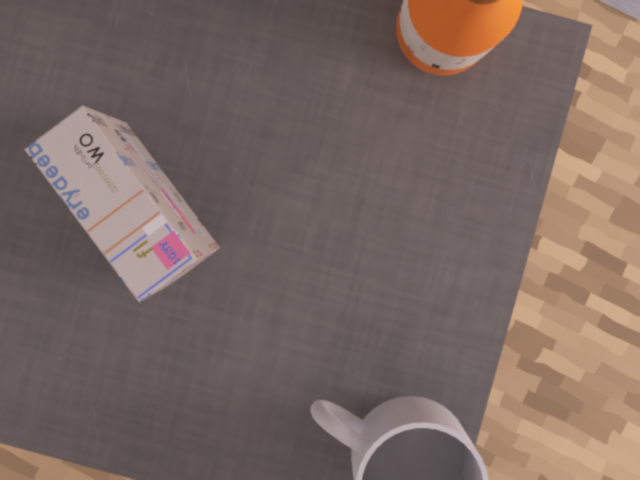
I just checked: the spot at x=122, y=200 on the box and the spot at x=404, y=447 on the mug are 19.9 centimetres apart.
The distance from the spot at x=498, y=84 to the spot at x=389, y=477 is 18.8 centimetres.
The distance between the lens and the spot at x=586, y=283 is 64.2 centimetres.
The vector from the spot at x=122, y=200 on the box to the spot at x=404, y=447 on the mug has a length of 19.9 centimetres.
